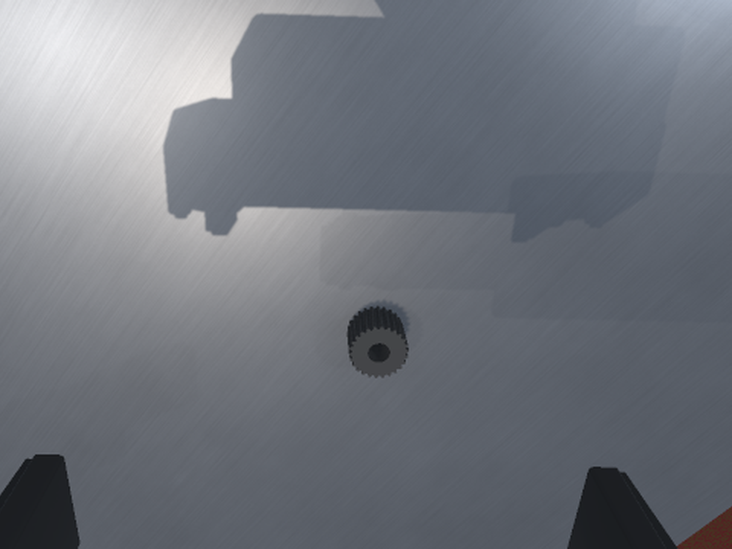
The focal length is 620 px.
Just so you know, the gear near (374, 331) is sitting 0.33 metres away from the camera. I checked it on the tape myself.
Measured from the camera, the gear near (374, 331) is 0.33 metres away.
